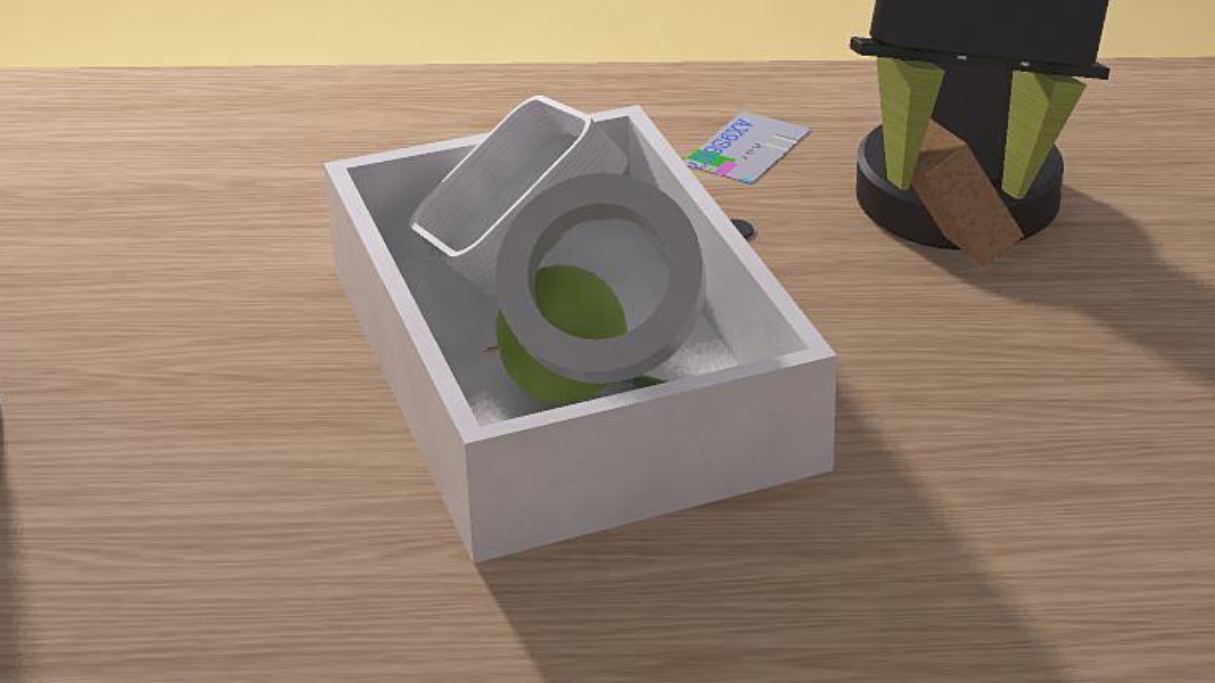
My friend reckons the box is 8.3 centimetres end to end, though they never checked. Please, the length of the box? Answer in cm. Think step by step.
Distance from the camera ≈ 104.3 cm
Opposite edges: (924, 141), (997, 255)
Size in the image = √((997 - 924)² + (255 - 141)²) = 135 px
Focal length ≈ 2170 px
Real size = distance from the camera · size in the image / focal length = 104.3 · 135 / 2170 = 6.5 cm
